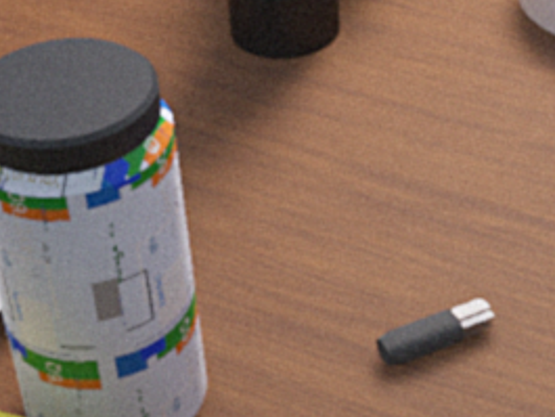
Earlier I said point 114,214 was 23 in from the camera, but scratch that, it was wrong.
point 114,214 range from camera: 21 in
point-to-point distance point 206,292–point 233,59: 7.3 in
